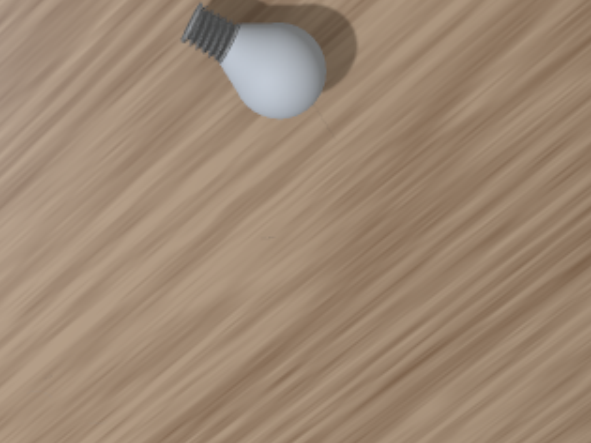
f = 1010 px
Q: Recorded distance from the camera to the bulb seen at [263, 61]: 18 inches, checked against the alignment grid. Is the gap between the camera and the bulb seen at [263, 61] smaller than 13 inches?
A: No.
